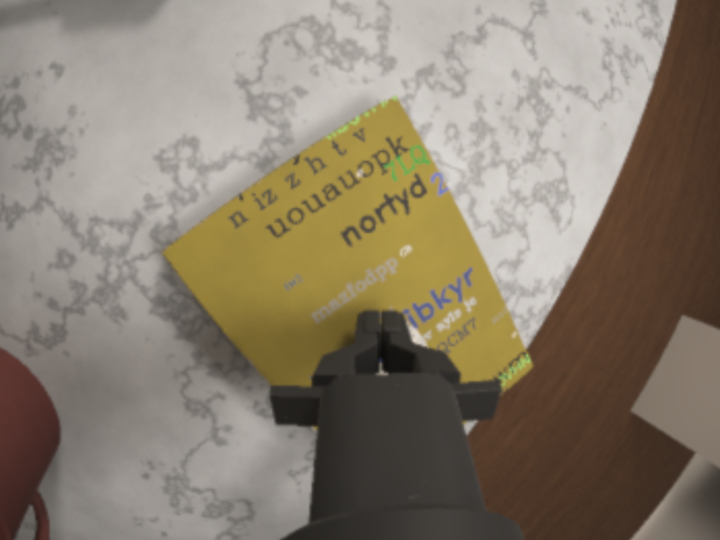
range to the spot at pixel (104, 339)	17.5 cm
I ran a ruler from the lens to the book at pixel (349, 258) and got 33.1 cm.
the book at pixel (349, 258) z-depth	33.1 cm
